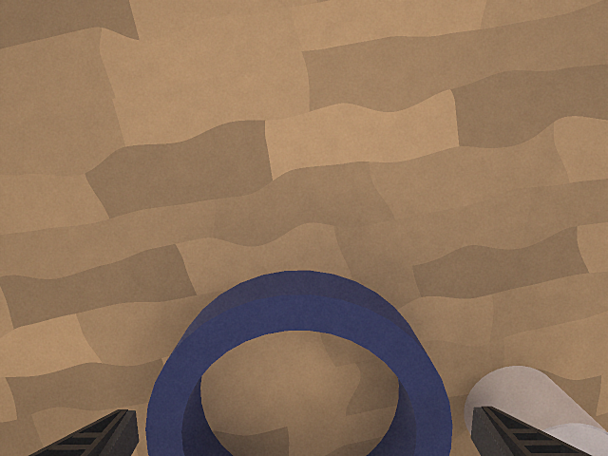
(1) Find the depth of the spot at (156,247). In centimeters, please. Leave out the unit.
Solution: 13.9
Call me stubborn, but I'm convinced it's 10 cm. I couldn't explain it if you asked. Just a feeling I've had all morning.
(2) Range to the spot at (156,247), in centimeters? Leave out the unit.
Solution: 13.9
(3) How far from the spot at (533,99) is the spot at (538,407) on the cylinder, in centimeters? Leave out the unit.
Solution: 10
